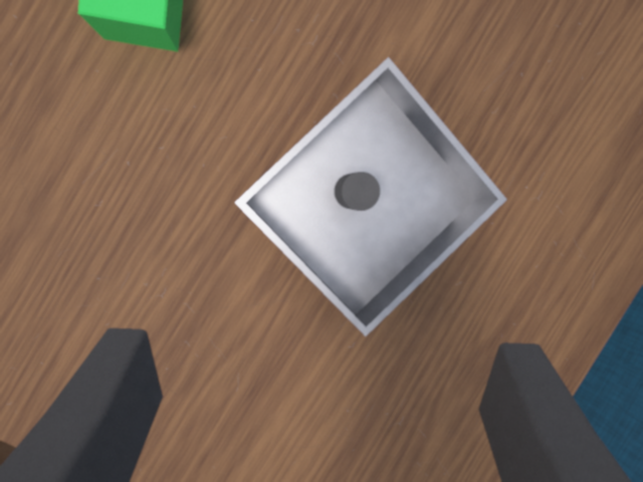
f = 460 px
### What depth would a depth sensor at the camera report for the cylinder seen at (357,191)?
around 34.5 centimeters

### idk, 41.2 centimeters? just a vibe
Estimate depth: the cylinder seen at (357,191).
around 34.5 centimeters

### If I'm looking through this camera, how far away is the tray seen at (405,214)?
around 38.9 centimeters

